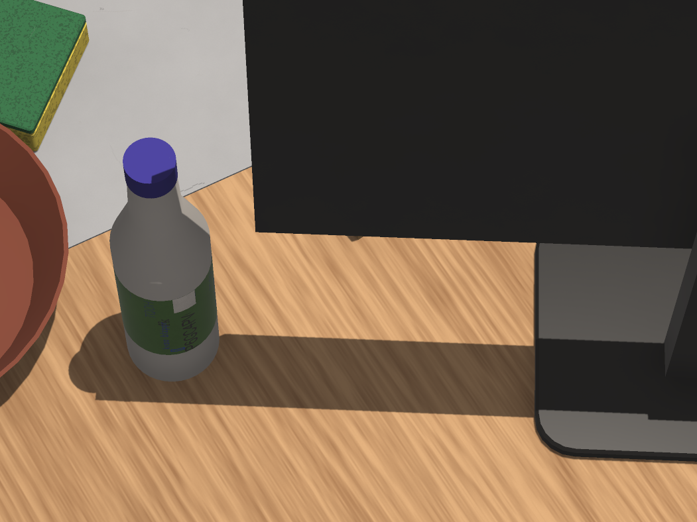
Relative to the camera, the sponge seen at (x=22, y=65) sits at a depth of 1565 millimeters.
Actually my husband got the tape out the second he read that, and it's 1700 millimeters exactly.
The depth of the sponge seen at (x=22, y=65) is 1700 millimeters.
